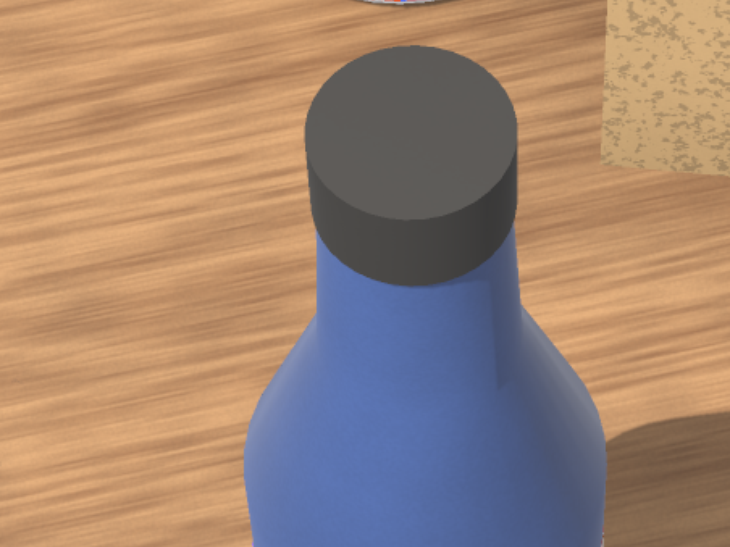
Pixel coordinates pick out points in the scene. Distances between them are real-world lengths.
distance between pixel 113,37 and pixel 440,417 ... 284 mm
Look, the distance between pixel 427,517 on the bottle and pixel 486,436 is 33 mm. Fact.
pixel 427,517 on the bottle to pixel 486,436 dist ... 33 mm
